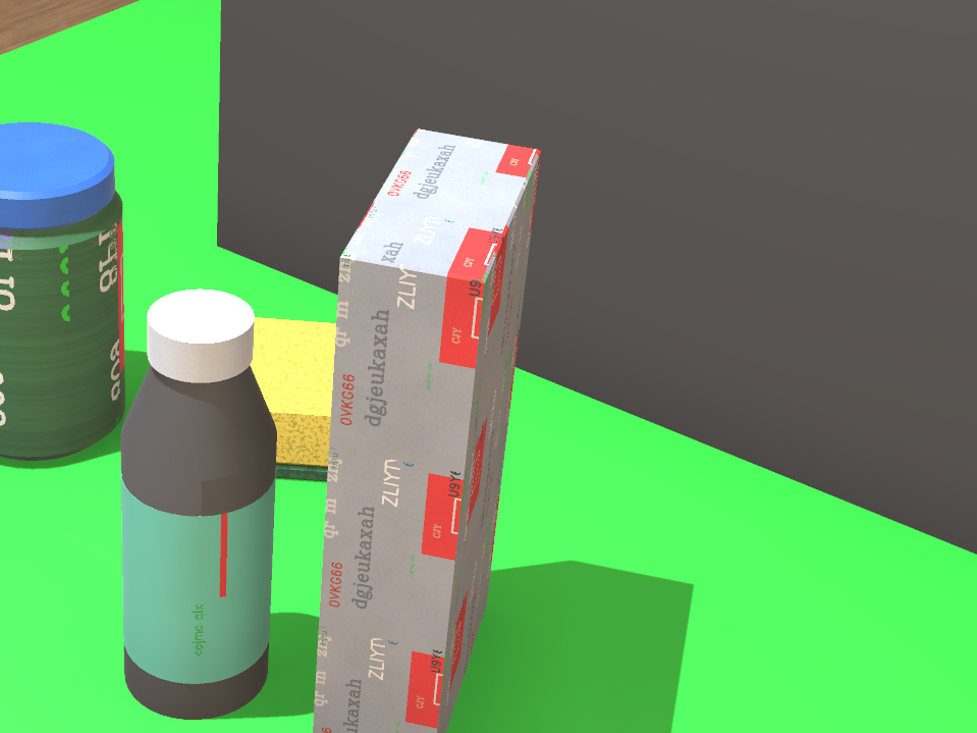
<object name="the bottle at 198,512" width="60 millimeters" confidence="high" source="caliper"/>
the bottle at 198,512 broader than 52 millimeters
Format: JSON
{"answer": true}
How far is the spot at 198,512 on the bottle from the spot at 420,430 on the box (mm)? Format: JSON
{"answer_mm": 105}
